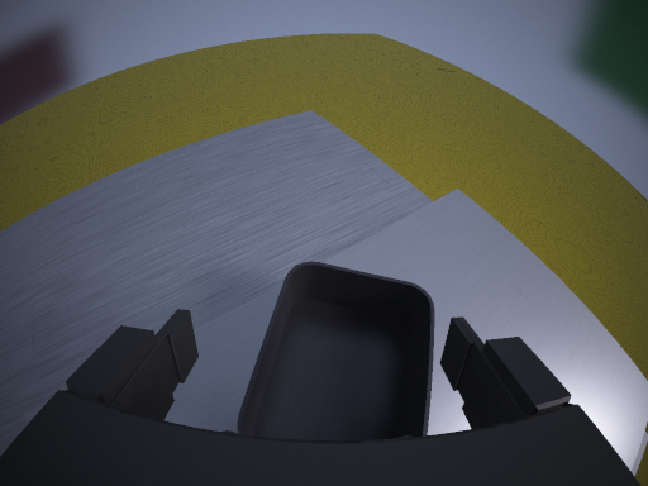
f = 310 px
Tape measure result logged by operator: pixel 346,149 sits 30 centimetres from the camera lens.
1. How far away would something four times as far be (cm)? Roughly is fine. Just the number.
120
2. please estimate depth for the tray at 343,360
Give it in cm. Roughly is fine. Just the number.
16
